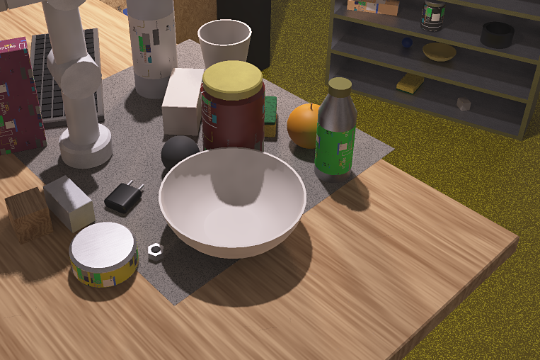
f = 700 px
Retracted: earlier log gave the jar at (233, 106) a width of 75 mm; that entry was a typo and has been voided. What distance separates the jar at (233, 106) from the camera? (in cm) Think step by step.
Actual size ~ 8.6 cm
Opposite edges: (201, 105), (264, 105)
Apparent size = 264 - 201 = 63 px
Distance = focal length * actual size / apparent size = 700 * 8.6 / 63 = 95.6 cm
